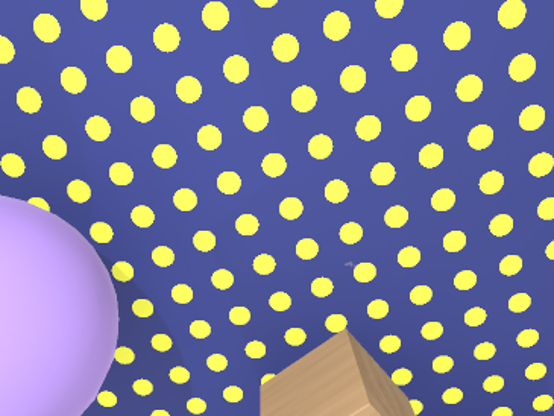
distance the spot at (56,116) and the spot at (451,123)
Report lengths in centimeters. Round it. approximately 10 centimeters
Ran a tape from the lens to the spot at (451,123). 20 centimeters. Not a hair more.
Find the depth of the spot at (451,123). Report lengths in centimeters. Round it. 20 centimeters
